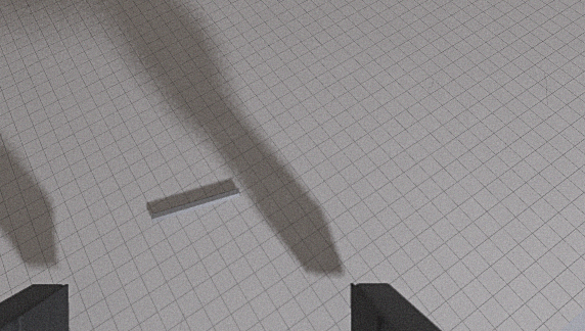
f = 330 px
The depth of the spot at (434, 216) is 157 millimeters.
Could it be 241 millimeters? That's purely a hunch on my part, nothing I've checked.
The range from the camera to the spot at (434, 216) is 157 millimeters.
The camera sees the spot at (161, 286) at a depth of 131 millimeters.
